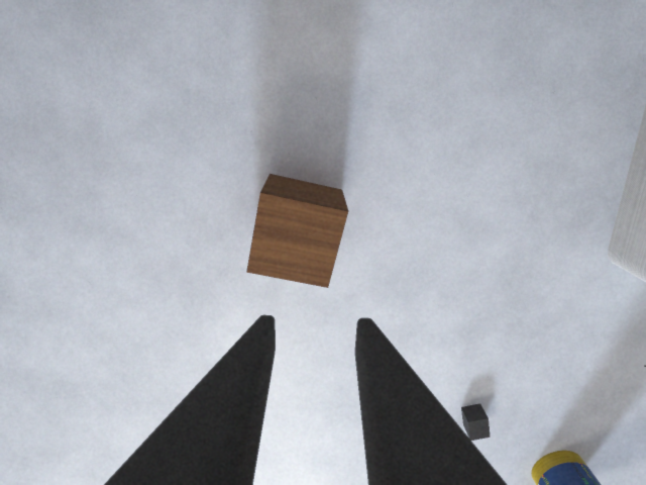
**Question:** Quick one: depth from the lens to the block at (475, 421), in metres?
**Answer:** roughly 0.391 metres

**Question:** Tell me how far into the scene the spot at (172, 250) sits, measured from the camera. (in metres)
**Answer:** roughly 0.333 metres

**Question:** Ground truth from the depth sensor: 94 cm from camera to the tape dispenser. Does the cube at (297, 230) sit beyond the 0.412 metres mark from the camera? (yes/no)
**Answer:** no

